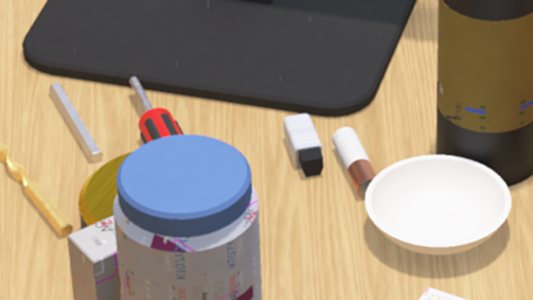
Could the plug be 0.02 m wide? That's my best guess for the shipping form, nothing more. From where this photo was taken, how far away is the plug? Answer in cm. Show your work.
Physical size ≈ 1.8 cm
Opposite edges: (289, 151), (318, 140)
Size in the image = √((318 - 289)² + (151 - 140)²) = 31 px
Focal length ≈ 2600 px
Depth = focal length × physical size / size in the image = 2600 × 1.8 / 31 = 151.0 cm
